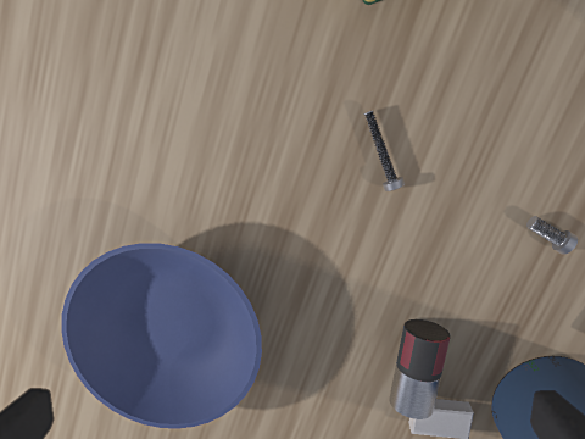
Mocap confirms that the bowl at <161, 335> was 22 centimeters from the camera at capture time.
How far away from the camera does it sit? 22 centimeters.
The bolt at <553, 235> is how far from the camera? About 19 centimeters.
